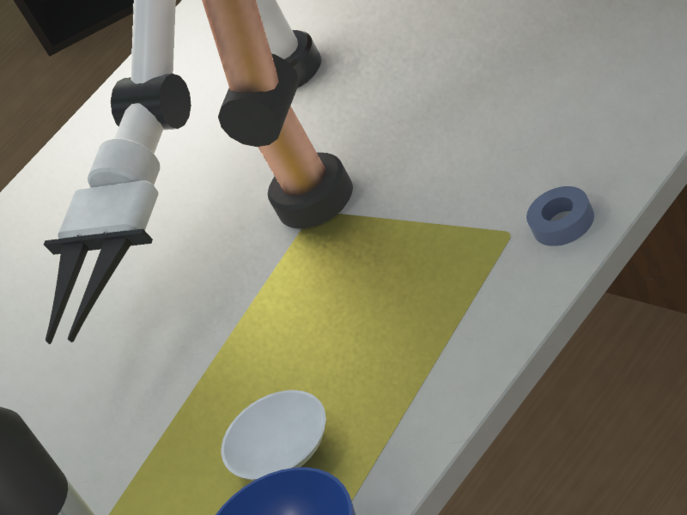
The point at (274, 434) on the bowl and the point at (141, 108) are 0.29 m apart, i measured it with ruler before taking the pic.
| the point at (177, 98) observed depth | 1.62 m |
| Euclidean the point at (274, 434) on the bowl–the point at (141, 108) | 0.29 m |
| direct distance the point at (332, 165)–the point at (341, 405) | 0.24 m |
